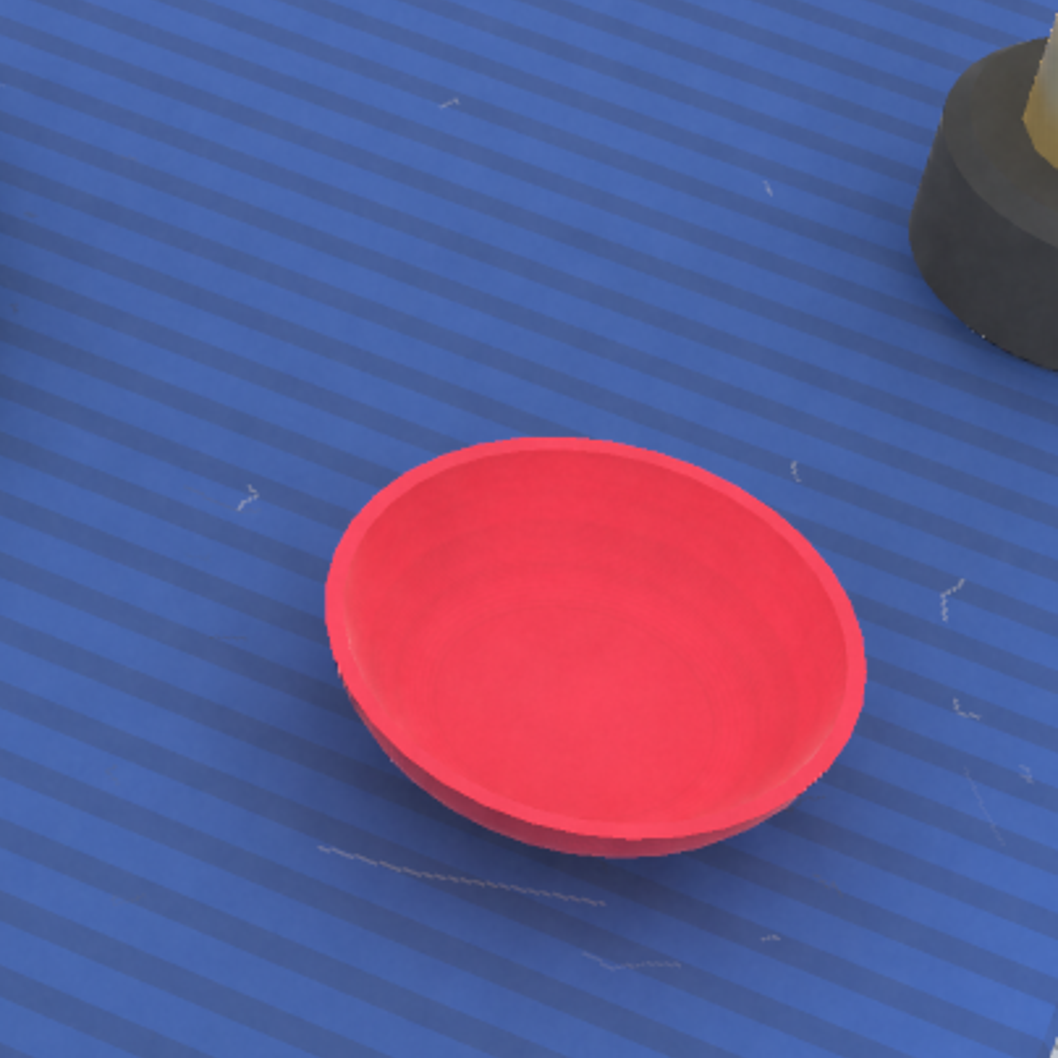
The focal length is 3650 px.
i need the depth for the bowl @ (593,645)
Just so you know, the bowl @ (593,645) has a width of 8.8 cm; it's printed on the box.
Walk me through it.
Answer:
True size ≈ 8.8 cm (from the question)
Opposite edges: (329, 587), (857, 709)
Size in pixels = √((857 − 329)² + (709 − 587)²) = 542 px
Depth = focal length × true size / size in pixels = 3650 × 8.8 / 542 = 59.3 cm
